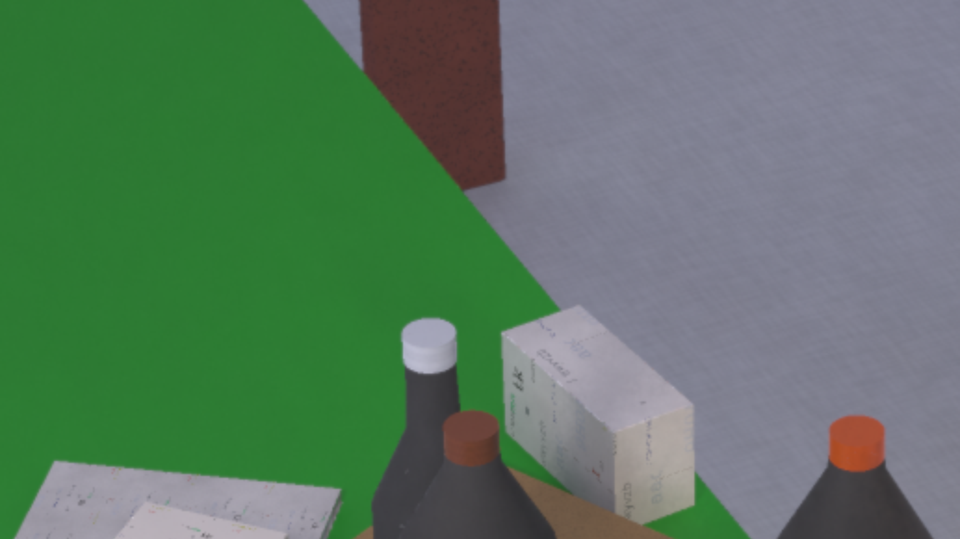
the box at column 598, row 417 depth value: 2.9m
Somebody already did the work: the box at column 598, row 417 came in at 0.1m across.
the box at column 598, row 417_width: 0.1m
